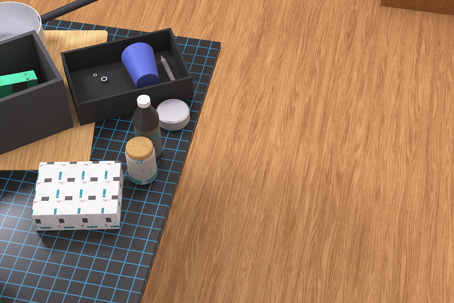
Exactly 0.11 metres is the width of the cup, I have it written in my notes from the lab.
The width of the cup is 0.11 metres.
